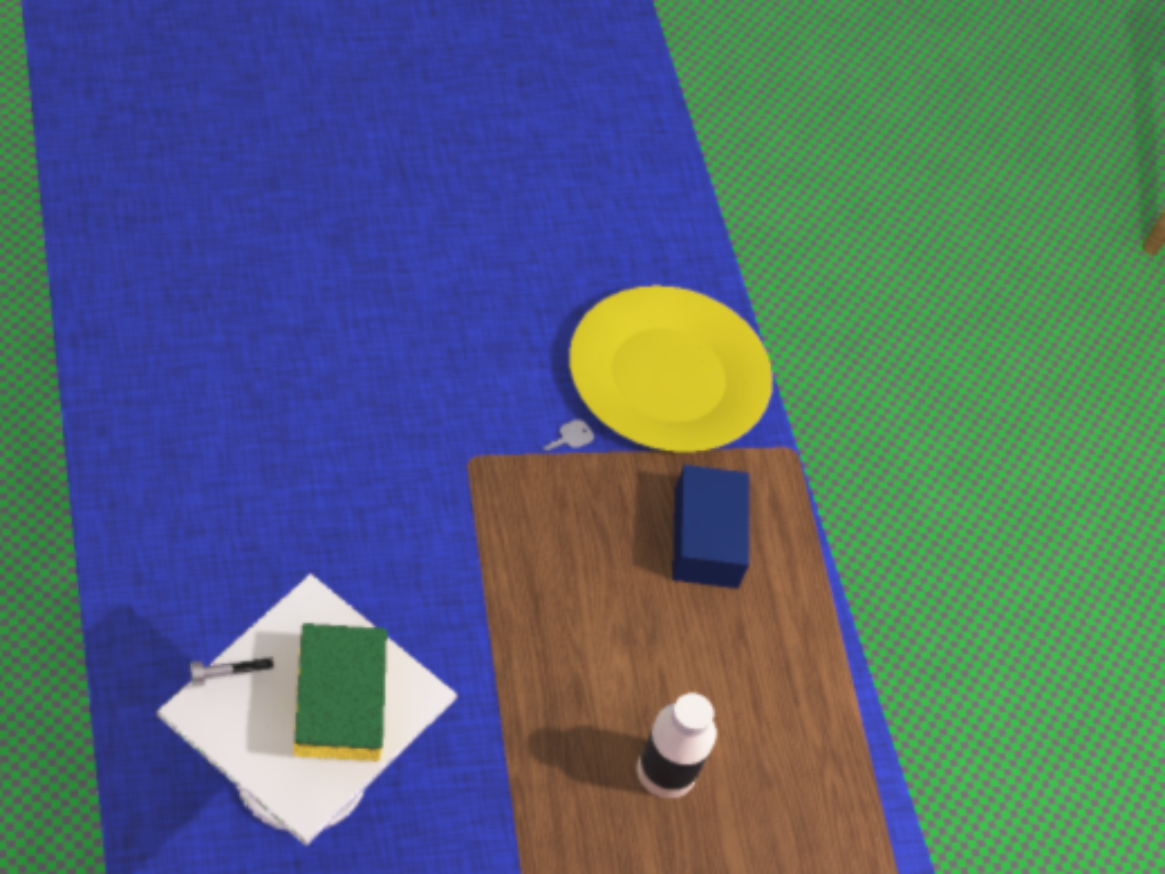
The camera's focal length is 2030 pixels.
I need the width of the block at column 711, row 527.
Something like 0.2 feet.

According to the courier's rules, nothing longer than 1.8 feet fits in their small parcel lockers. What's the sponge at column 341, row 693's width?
I'd put it at 0.2 feet.

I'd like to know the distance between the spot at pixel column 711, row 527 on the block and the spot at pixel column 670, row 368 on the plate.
That's roughly 0.6 feet.

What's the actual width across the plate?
0.6 feet or so.

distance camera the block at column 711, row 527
Close to 5.6 feet.

